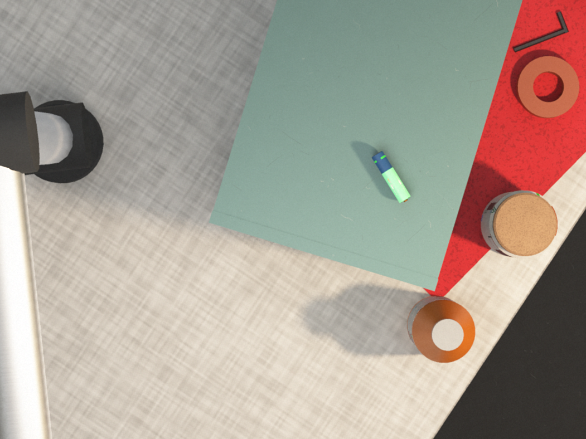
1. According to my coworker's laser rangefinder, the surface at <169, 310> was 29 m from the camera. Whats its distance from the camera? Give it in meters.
29 m can't be right. It looks like about 2.19 m.
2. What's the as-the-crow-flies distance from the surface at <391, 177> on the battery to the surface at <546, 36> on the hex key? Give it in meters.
0.53 m
